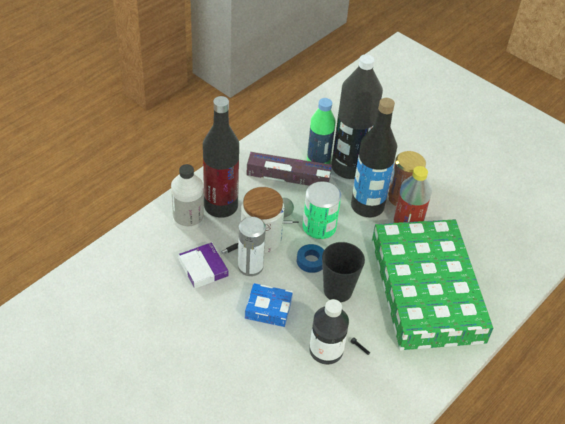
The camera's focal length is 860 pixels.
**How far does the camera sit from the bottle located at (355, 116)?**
1.84 m

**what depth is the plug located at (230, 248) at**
1.81 m

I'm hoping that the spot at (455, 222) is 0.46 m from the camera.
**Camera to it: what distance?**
1.84 m

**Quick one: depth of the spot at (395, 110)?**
2.15 m

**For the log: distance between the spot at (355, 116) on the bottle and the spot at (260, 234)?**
0.35 m

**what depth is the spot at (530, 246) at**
1.88 m

